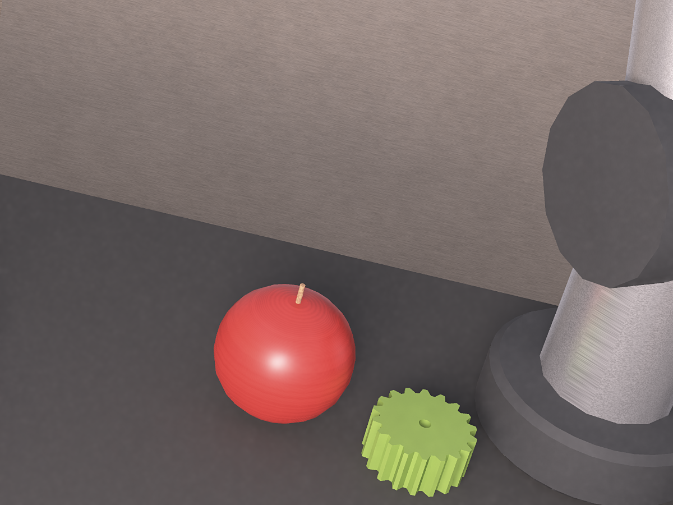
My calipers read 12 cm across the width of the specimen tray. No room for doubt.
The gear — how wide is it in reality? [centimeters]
5 cm
